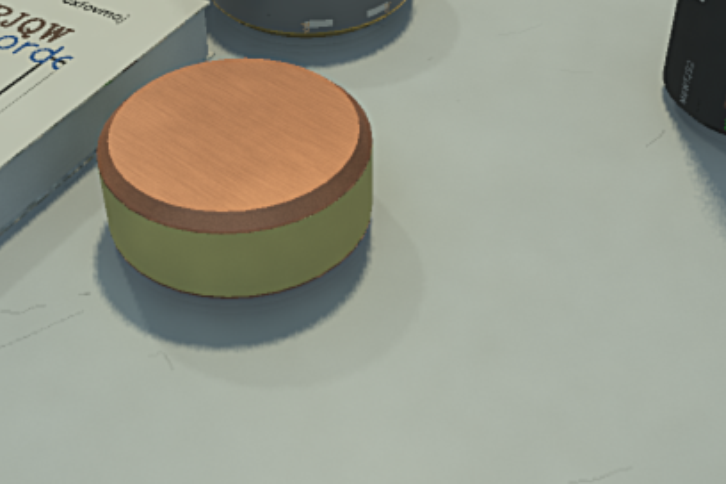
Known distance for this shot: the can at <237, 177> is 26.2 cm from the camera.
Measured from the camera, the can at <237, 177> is 26.2 cm away.
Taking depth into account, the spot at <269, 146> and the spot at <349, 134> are 1.9 cm apart.
